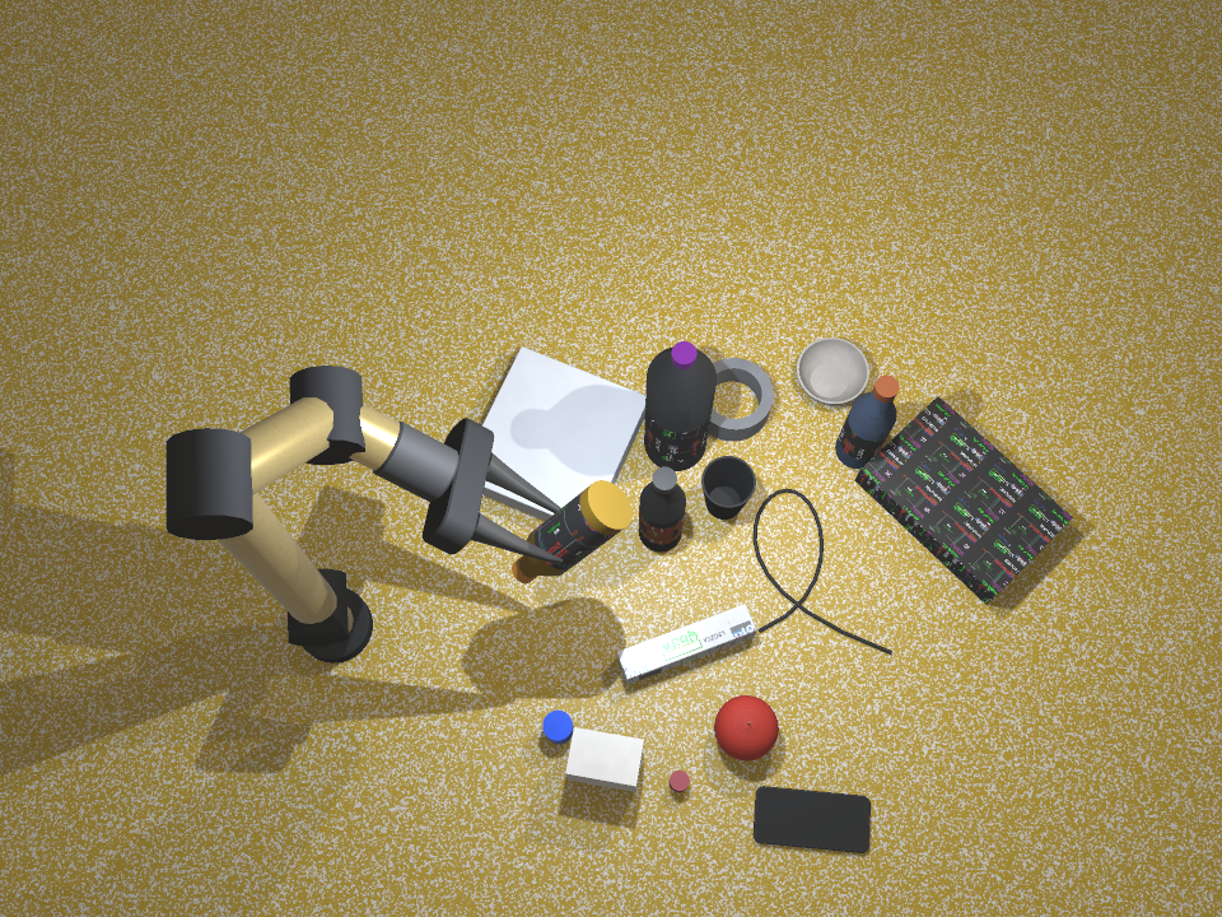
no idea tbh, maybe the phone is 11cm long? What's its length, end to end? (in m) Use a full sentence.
The longest visible dimension of the phone is 0.15 metres.

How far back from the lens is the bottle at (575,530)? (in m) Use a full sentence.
The camera sees the bottle at (575,530) at a depth of 1.43 metres.

